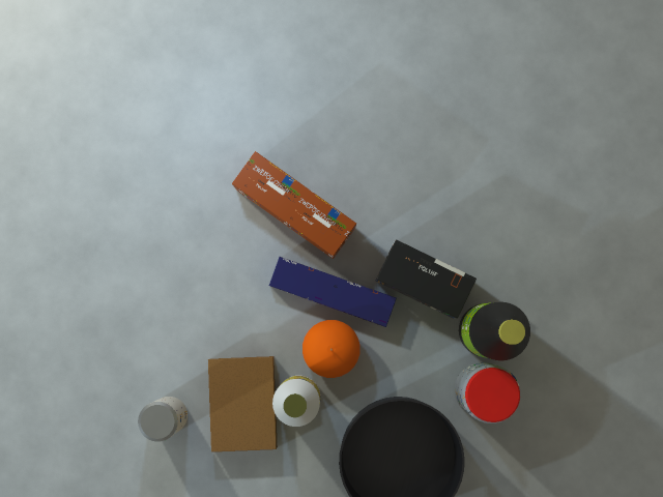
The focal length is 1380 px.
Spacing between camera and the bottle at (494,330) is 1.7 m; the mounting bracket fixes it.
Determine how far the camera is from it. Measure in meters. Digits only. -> 1.7
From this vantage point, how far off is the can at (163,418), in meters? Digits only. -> 1.8
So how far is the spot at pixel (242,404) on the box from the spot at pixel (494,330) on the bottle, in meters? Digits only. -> 0.4
